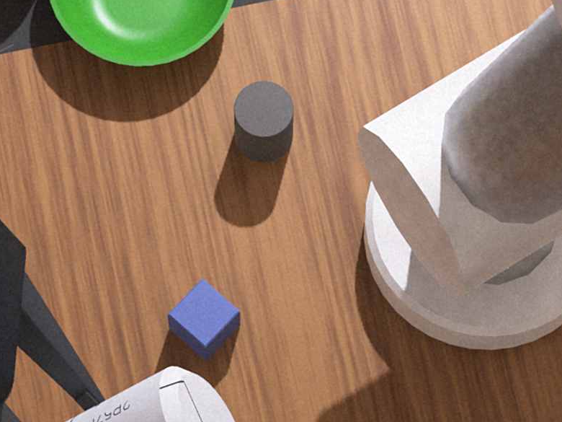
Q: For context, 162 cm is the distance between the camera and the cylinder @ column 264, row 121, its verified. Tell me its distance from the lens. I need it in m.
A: 1.62 meters
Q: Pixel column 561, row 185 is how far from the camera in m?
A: 1.36 meters
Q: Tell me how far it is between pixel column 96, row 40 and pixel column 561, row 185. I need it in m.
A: 0.39 meters
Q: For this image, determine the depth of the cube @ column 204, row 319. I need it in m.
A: 1.6 meters
